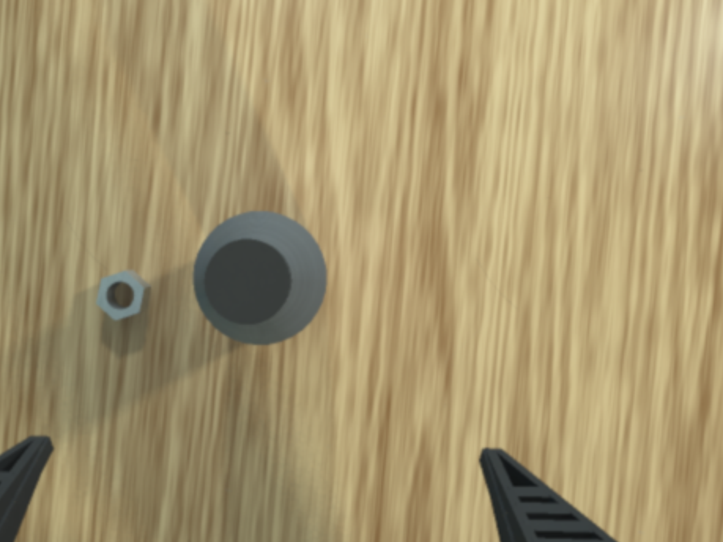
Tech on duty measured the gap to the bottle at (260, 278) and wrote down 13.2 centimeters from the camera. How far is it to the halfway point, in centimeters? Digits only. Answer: 6.6
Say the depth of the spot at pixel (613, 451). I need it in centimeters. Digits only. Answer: 24.5
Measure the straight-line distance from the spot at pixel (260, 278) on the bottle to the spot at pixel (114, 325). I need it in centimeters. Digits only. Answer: 12.7
